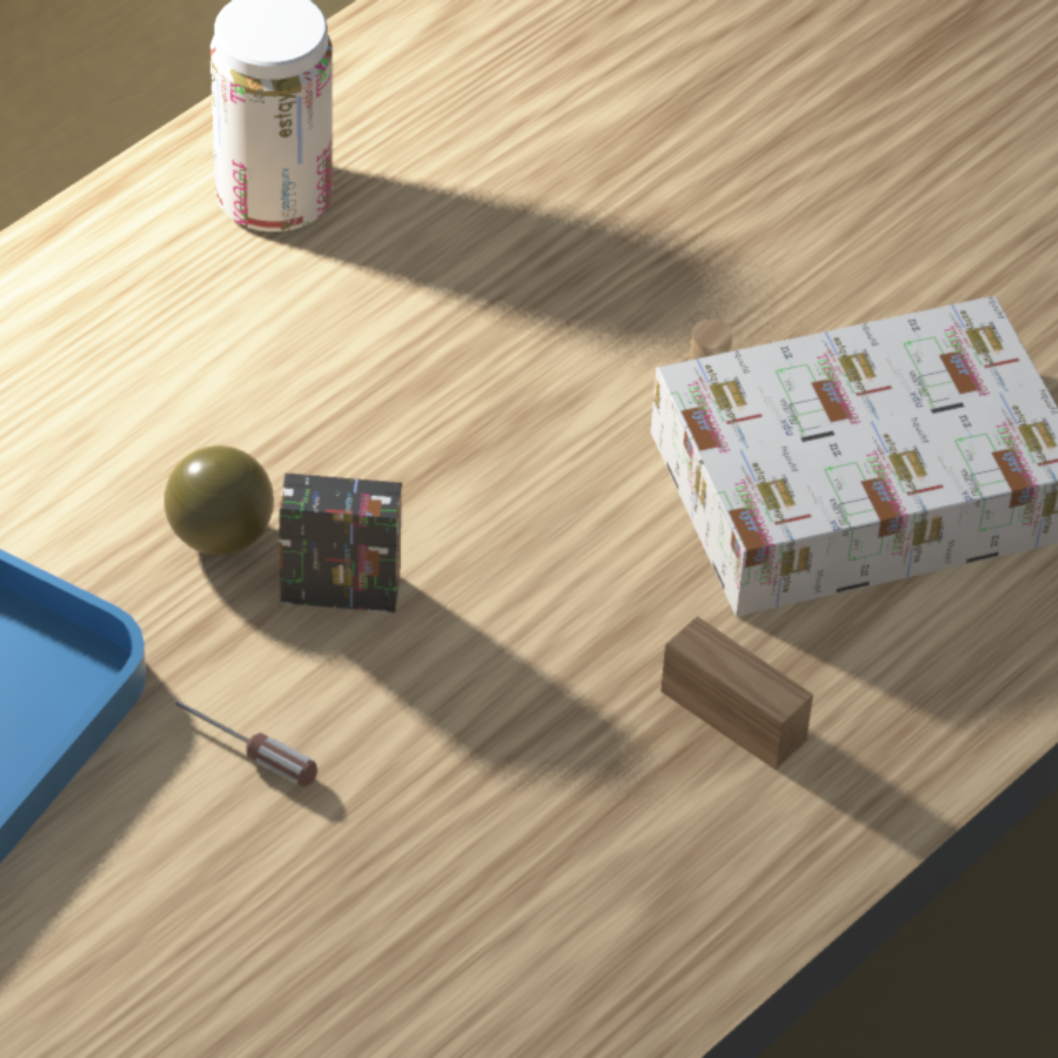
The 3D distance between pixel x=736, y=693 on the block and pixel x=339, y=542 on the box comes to 0.25 metres.
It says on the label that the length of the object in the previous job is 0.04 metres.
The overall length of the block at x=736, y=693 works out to 0.1 metres.
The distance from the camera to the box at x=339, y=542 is 2.31 metres.
